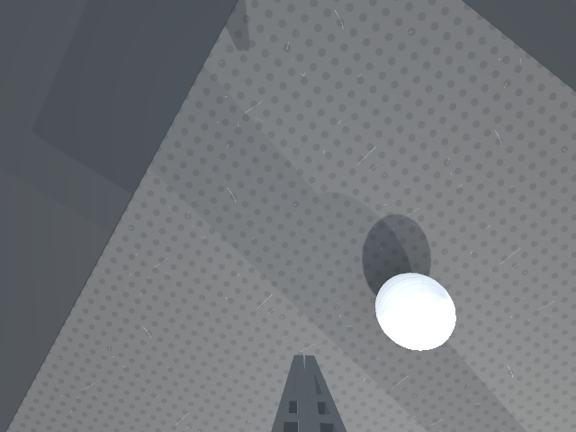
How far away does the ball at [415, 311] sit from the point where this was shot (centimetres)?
19.5 centimetres.
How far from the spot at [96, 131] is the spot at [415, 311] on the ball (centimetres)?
117.8 centimetres.
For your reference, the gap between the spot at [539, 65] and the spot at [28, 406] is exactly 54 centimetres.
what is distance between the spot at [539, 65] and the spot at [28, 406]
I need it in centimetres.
54 centimetres.
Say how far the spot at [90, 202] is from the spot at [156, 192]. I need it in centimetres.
105.4 centimetres.
